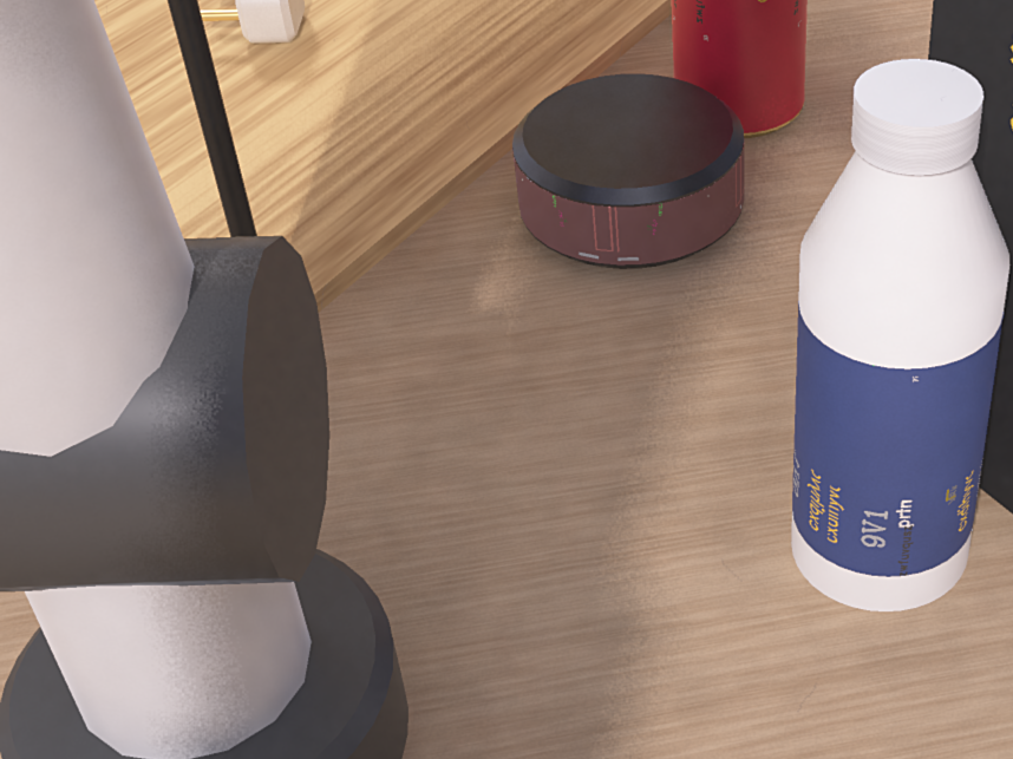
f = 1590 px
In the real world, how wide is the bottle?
0.051 m
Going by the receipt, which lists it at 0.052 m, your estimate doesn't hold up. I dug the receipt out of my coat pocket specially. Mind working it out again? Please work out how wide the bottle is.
0.052 m
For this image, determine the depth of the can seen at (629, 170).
0.572 m
